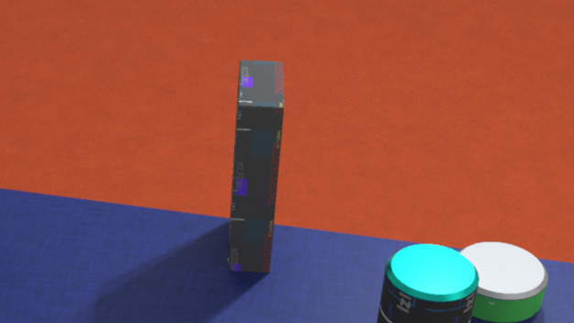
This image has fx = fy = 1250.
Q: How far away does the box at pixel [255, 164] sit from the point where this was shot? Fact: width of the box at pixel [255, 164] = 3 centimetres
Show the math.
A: Real size: about 3.0 cm (as stated)
Endpoints: (234, 165), (279, 167)
Apparent size = sqrt((279 - 234)^2 + (167 - 165)^2) = 45 px
Depth = focal length * real size / apparent size = 1250 * 3.0 / 45 = 83.3 cm
